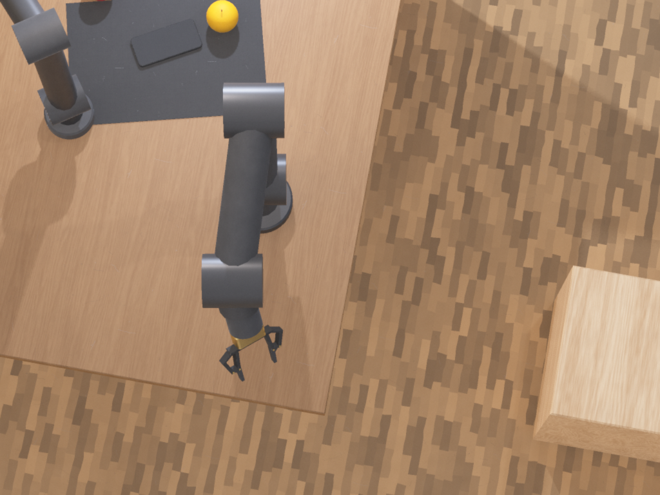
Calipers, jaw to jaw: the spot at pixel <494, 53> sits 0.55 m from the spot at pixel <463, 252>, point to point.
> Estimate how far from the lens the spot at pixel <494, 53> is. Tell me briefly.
That's 5.42 m.
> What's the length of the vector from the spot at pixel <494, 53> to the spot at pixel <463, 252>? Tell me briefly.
0.55 m
